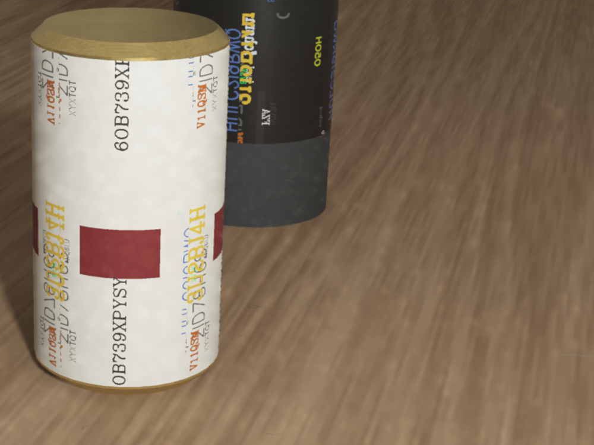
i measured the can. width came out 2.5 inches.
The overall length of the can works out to 5.2 inches.
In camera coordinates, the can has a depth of 17.2 inches.
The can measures 2.5 inches across.
